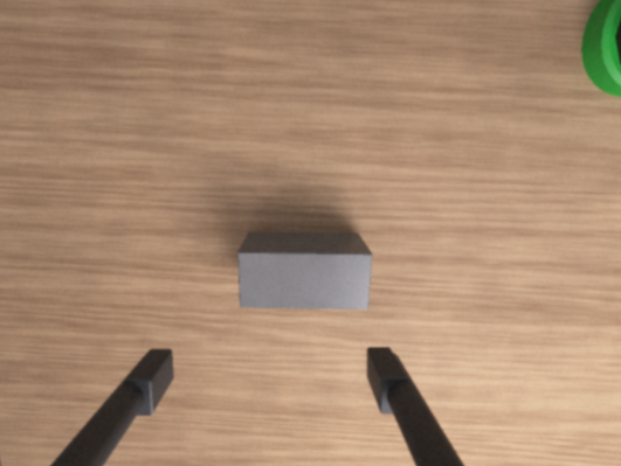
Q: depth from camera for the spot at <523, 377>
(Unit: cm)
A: Roughly 34.3 cm
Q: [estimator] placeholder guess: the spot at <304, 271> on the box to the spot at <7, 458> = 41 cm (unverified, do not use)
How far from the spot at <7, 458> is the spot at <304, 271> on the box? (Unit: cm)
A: Roughly 42.2 cm
